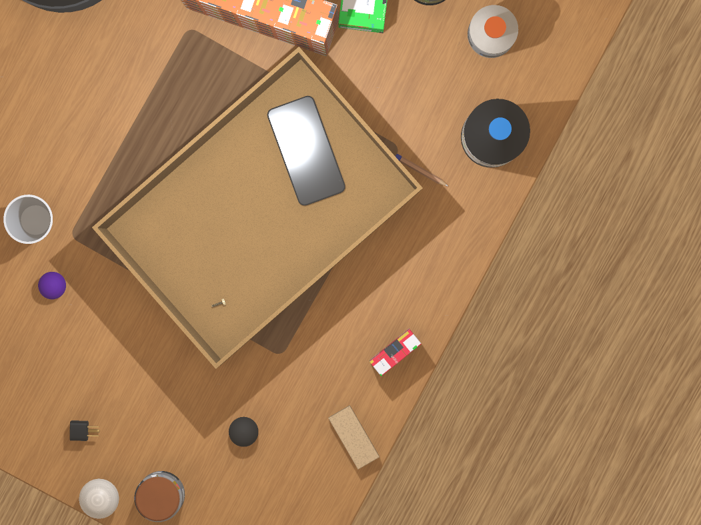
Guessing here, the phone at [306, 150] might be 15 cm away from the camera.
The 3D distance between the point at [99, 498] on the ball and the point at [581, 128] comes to 135 cm.
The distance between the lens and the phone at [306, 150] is 474 cm.
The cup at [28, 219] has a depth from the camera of 475 cm.
